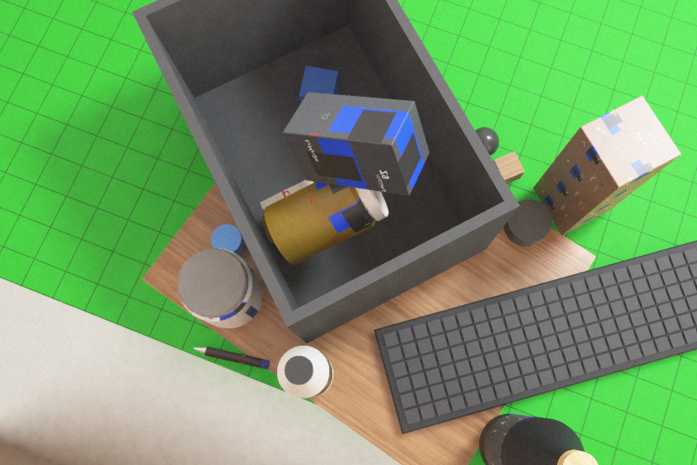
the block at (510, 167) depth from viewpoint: 92 centimetres
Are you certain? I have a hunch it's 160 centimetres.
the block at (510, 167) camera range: 92 centimetres
